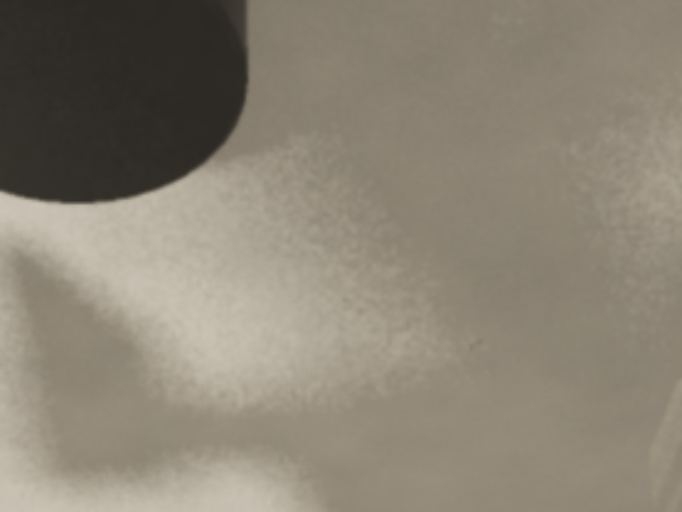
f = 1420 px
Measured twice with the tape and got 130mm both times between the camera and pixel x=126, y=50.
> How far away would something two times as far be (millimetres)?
260mm.
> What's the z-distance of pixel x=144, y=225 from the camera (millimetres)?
187mm.
